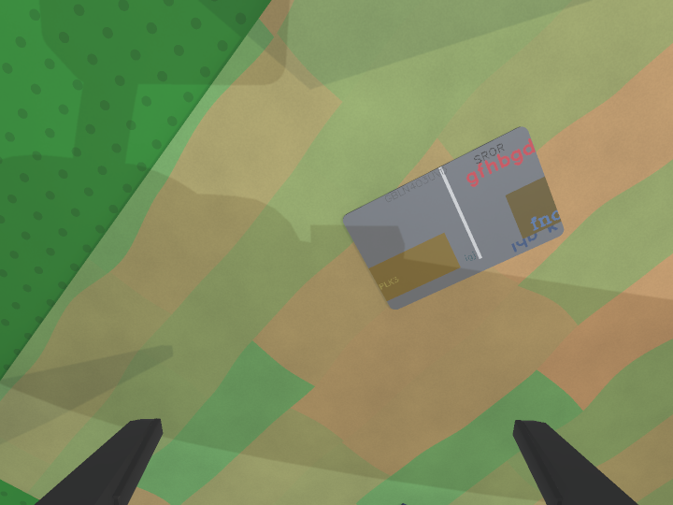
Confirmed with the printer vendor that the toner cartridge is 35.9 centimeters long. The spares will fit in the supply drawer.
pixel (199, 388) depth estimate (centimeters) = 24.1
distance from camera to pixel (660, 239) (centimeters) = 20.8
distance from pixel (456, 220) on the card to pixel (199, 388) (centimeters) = 15.6
